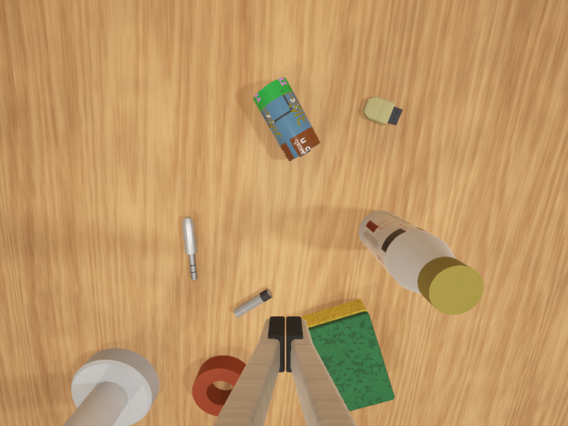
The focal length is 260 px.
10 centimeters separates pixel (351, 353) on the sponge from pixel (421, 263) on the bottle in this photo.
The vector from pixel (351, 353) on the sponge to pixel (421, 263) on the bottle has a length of 10 centimeters.
